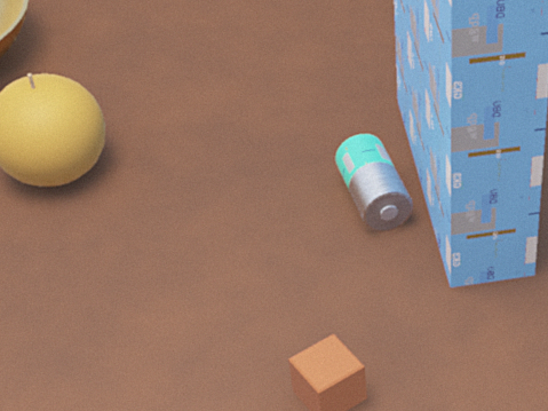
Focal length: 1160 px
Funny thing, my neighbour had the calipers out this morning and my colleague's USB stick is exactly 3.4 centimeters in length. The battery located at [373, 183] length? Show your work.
Distance from the camera ~ 74.9 cm
Edges: (351, 137), (396, 227)
Apparent span = sqrt((396 - 351)**2 + (227 - 137)**2) = 101 px
Physical span = distance from the camera * apparent span / focal length = 74.9 * 101 / 1160 = 6.5 cm
